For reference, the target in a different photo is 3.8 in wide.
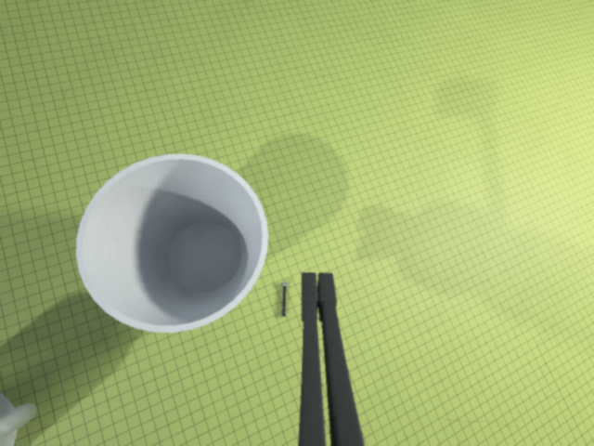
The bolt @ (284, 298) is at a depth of 9.1 in.
